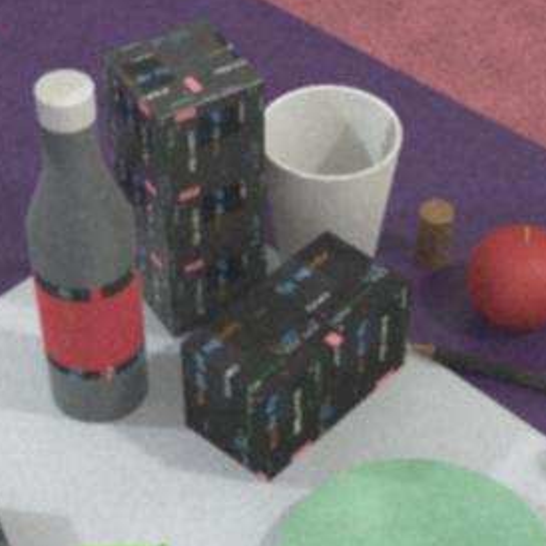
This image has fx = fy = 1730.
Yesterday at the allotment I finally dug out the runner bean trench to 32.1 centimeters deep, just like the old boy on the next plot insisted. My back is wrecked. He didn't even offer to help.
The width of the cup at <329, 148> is 7.7 centimeters.
